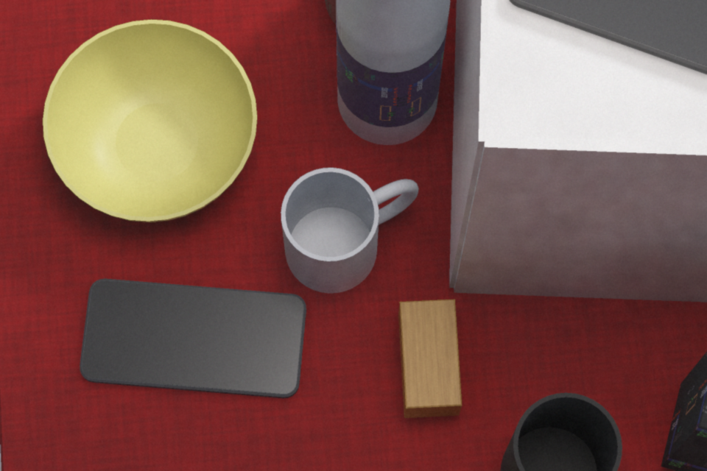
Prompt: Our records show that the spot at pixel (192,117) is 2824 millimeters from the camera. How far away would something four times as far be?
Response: 11296 millimeters.

